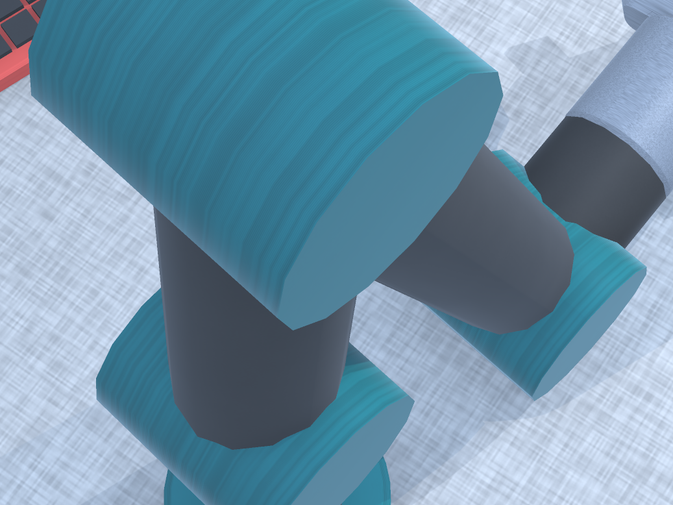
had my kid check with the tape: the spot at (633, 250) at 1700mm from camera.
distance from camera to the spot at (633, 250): 1700mm
